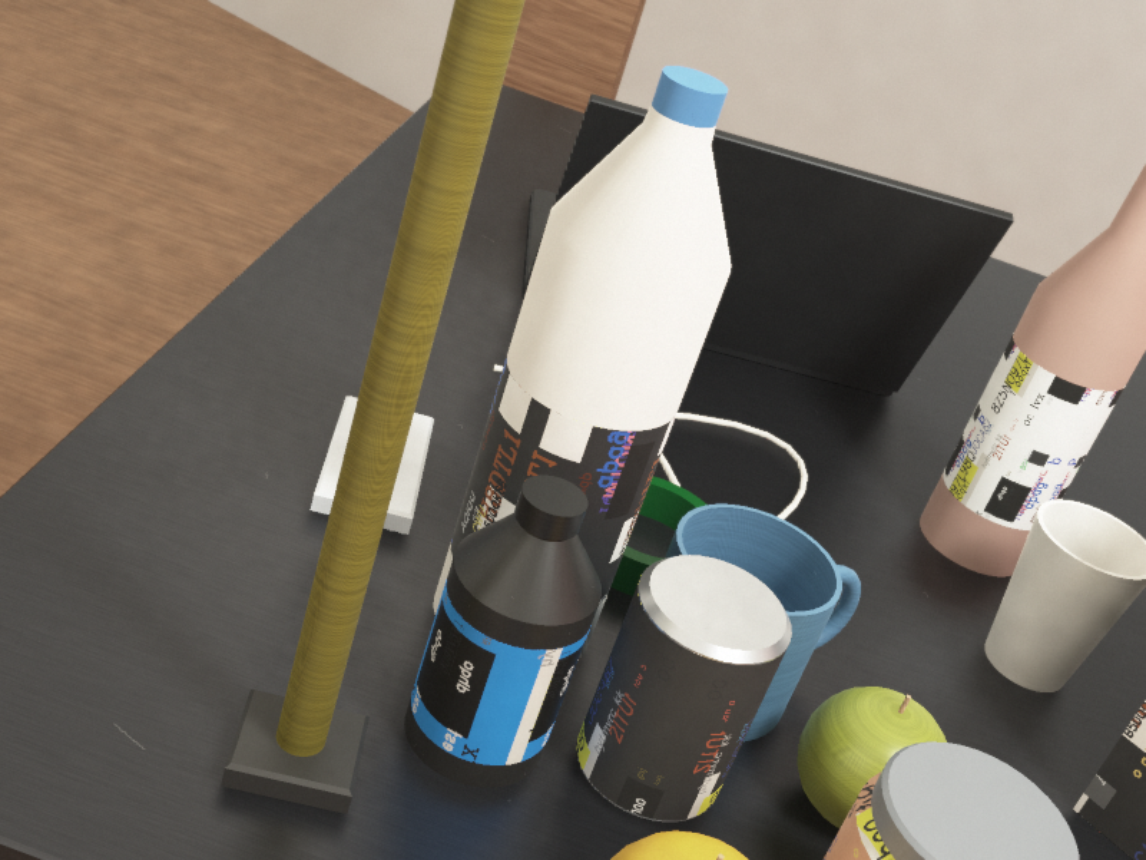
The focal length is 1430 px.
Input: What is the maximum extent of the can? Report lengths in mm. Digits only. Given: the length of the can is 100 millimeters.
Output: 100
